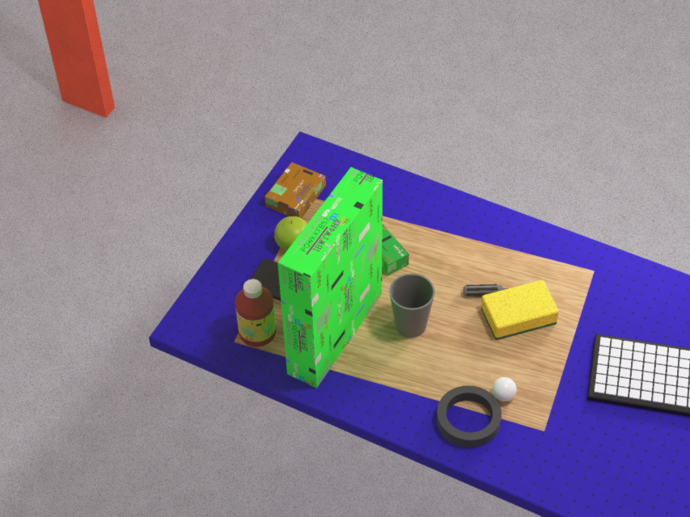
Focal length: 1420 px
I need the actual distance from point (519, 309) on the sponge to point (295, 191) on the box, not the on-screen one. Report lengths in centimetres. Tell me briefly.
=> Estimated: 48 centimeters.
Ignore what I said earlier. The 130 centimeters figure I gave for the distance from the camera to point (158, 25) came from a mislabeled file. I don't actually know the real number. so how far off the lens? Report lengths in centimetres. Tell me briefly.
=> It's 410 centimeters away.
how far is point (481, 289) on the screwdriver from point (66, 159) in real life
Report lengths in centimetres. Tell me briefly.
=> Approximately 167 centimeters.
